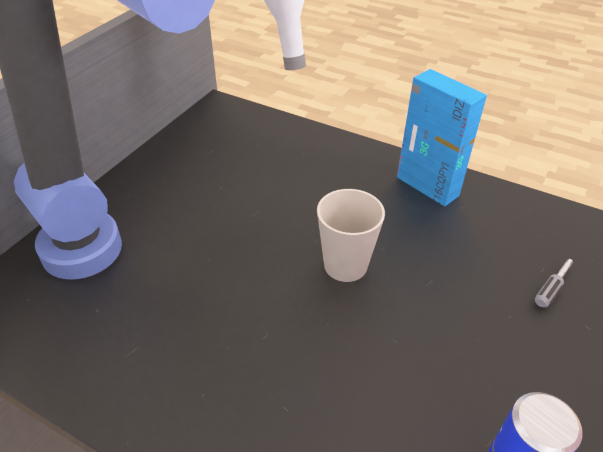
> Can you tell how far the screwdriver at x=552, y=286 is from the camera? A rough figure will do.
68 centimetres.
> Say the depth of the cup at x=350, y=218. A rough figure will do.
71 centimetres.
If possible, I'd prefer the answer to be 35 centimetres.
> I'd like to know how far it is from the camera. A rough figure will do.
71 centimetres.
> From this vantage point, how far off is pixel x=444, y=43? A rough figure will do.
298 centimetres.
